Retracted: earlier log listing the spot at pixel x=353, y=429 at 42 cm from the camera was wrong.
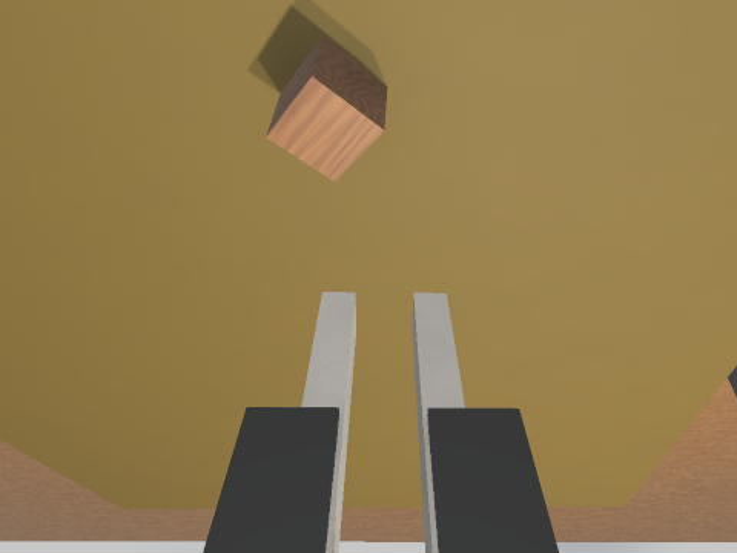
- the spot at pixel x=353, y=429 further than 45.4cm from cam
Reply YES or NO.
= YES.
